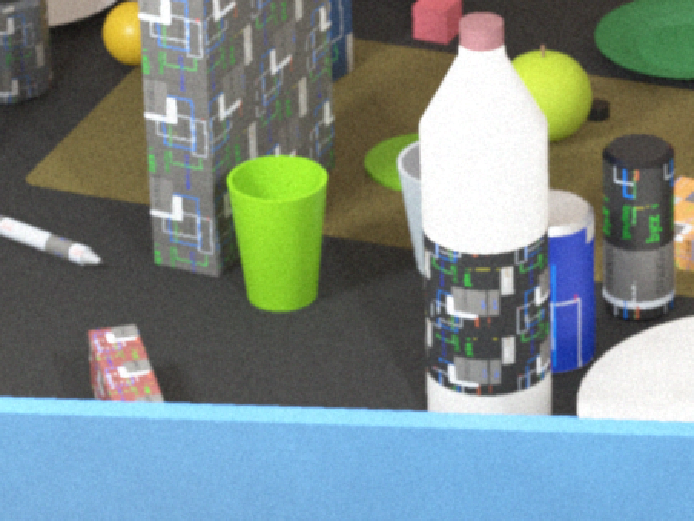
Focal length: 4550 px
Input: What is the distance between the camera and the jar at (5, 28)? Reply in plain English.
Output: The distance between the lens and the jar at (5, 28) is 3.68 meters.
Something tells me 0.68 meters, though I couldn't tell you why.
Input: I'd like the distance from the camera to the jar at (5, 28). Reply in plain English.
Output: Along the camera's viewing axis, the jar at (5, 28) is 3.68 meters out.
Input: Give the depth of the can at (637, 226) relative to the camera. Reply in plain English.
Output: The depth of the can at (637, 226) is 3.33 meters.
